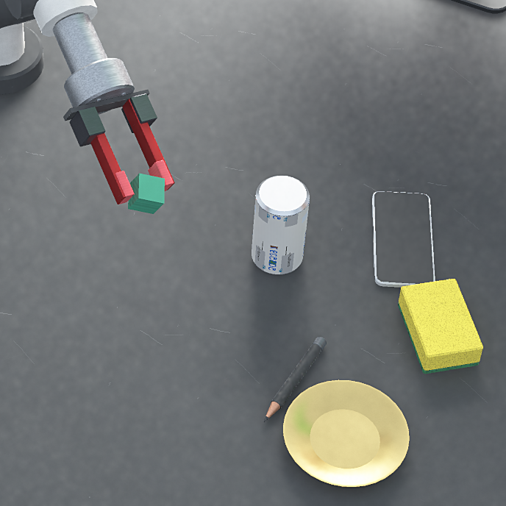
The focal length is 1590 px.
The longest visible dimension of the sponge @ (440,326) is 11 centimetres.
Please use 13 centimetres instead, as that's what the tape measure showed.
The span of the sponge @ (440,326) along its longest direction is 13 centimetres.
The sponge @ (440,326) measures 9 centimetres across.
